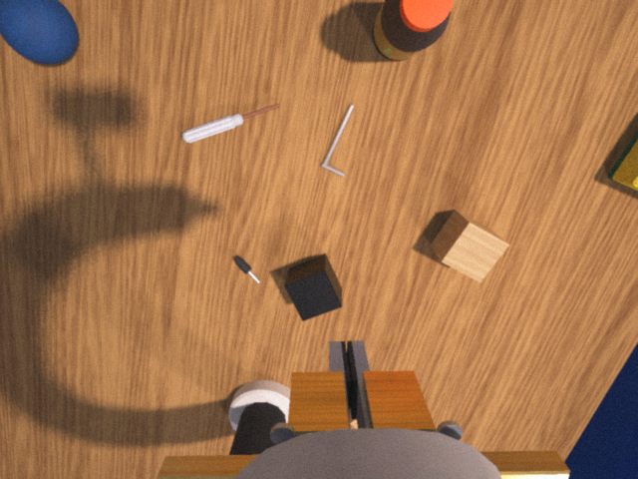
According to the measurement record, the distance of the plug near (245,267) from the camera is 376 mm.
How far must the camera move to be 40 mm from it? 336 mm
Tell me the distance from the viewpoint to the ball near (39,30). 275 mm
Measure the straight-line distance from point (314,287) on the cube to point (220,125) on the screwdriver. 166 mm
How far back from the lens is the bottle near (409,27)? 223 mm
